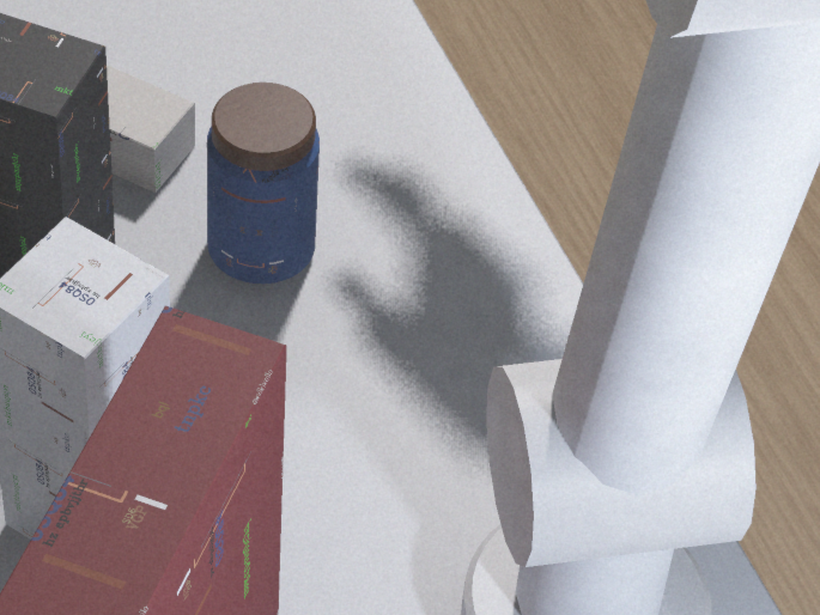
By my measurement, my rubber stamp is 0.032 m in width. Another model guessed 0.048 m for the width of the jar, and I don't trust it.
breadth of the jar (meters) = 0.064
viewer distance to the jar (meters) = 1.469
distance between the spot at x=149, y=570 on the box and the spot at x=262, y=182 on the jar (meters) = 0.459
